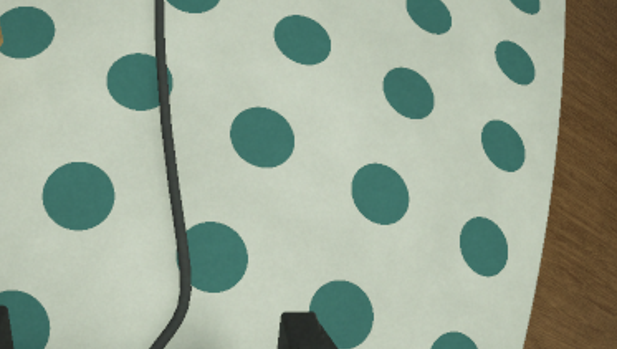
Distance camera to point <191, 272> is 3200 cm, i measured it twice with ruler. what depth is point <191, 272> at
I think there's been a mix-up: it looks like 21.8 cm, not 3200 cm.

